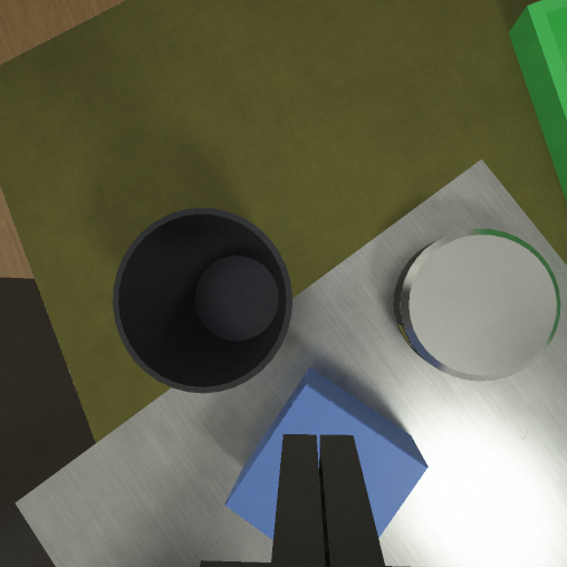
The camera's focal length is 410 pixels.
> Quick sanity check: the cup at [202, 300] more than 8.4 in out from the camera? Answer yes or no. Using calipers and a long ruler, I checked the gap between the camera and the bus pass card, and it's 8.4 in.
Yes.
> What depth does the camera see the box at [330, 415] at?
8.6 in.
